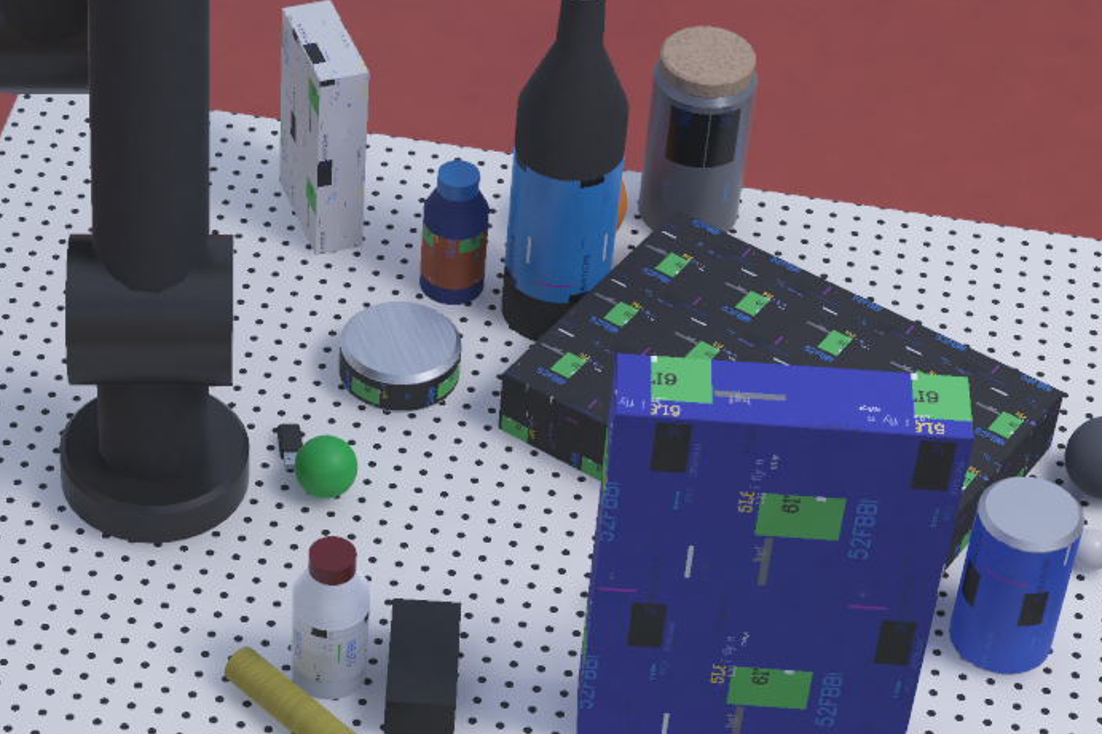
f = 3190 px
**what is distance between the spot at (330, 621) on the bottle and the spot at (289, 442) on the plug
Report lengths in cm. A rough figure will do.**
23 cm

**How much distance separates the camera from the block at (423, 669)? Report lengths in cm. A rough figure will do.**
201 cm

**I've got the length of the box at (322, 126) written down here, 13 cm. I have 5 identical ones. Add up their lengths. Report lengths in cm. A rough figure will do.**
65 cm

